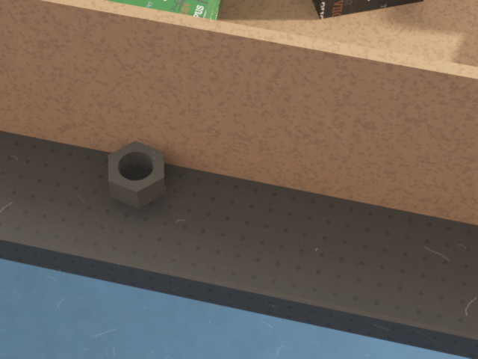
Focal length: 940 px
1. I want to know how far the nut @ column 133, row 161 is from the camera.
55.6cm
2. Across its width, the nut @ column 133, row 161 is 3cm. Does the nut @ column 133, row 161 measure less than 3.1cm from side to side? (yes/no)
yes
